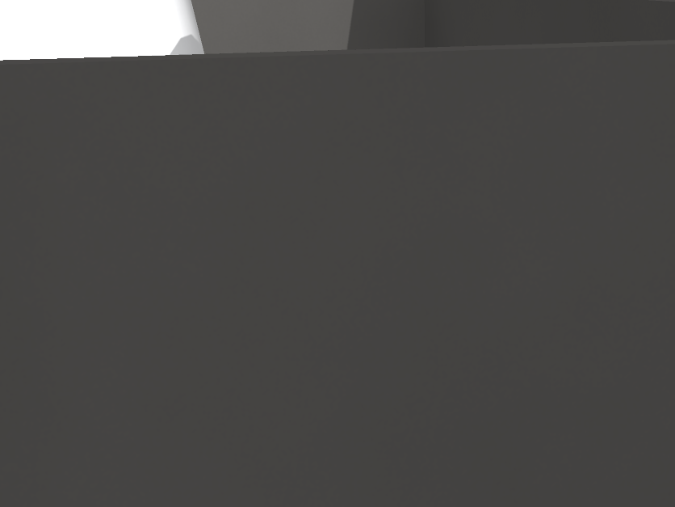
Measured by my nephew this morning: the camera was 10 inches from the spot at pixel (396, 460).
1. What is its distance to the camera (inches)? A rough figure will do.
10 inches
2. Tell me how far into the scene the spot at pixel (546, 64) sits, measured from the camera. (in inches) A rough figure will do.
10 inches
